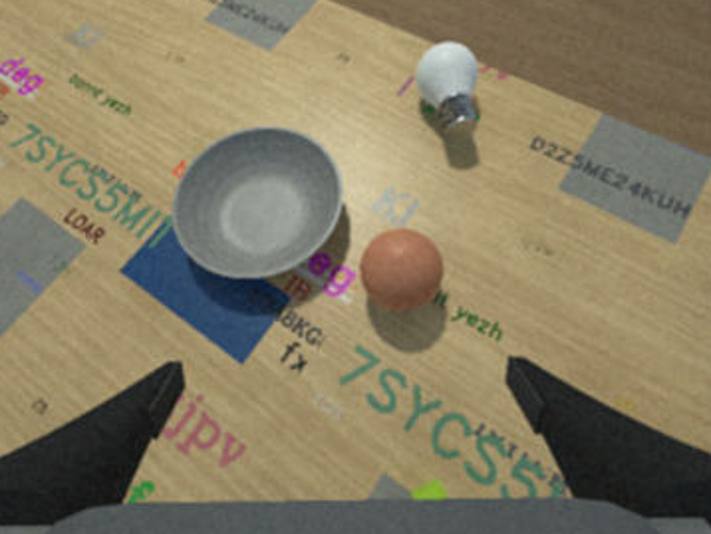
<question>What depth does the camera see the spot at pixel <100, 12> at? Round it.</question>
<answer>47 cm.</answer>
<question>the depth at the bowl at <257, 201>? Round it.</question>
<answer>37 cm.</answer>
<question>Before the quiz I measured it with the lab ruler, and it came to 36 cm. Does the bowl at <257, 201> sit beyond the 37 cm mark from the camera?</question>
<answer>No.</answer>
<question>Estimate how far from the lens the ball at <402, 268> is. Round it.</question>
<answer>28 cm.</answer>
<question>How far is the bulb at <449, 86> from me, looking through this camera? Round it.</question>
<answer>35 cm.</answer>
